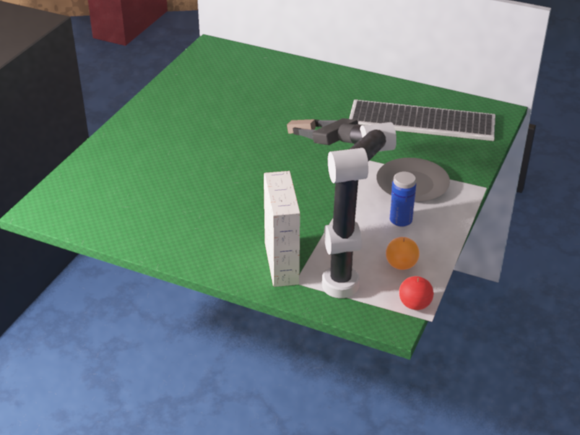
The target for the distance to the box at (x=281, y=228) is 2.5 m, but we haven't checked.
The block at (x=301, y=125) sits 2.55 m from the camera.
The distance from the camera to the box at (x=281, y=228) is 2.24 m.
